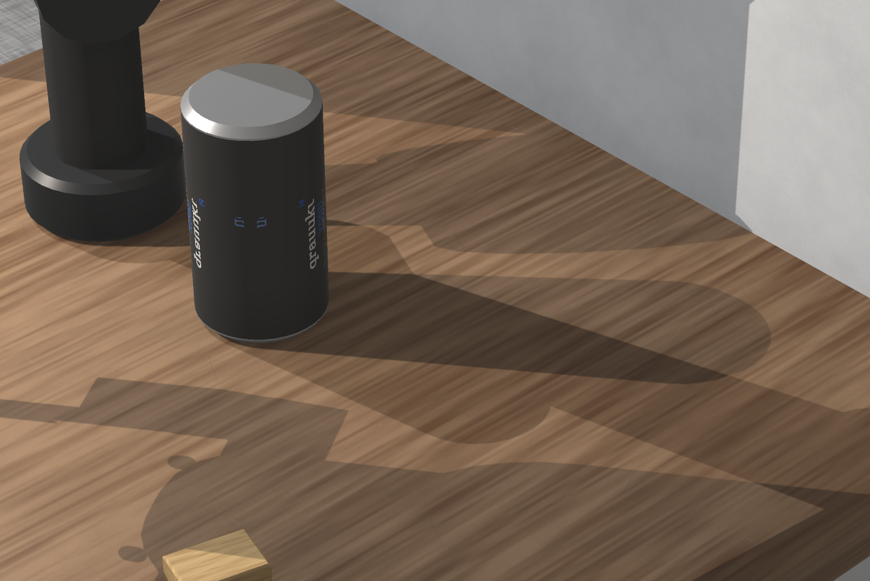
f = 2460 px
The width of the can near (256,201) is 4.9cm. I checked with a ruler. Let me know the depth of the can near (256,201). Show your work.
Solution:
Actual span = 4.9 cm (as stated)
Endpoints: (187, 205), (325, 200)
Span in the image = √((325 - 187)² + (205 - 200)²) = 138 px
Distance from the camera = focal length · actual span / span in the image = 2460 · 4.9 / 138 = 87.3 cm
